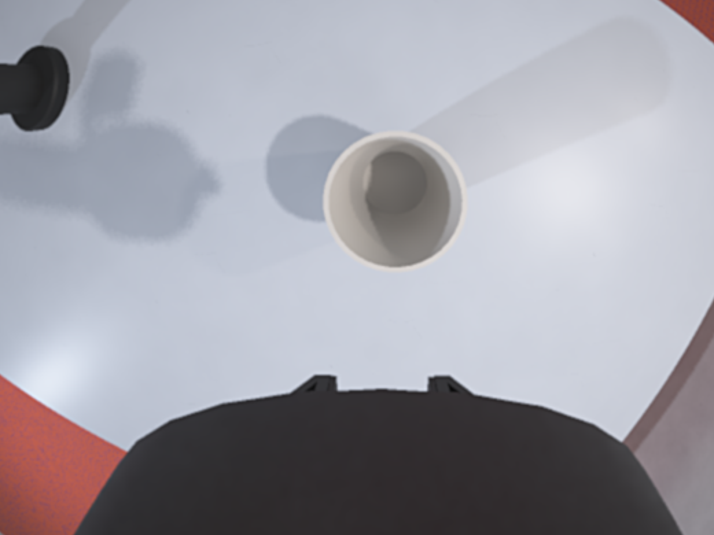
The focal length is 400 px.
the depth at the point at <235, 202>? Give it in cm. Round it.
32 centimetres.
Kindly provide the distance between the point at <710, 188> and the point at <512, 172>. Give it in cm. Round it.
22 centimetres.
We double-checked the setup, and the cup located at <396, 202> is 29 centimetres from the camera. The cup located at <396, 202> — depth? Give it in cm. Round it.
29 centimetres.
